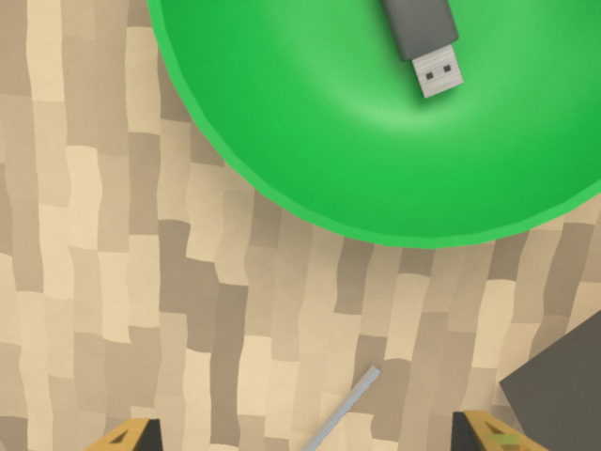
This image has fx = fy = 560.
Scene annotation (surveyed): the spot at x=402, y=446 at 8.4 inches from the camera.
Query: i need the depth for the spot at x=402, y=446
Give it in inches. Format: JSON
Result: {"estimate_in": 8.4}
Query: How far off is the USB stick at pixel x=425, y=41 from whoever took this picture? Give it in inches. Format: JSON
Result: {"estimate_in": 6.1}
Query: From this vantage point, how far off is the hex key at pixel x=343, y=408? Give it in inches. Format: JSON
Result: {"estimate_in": 8.1}
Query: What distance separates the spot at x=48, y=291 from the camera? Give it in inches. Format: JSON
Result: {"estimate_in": 7.8}
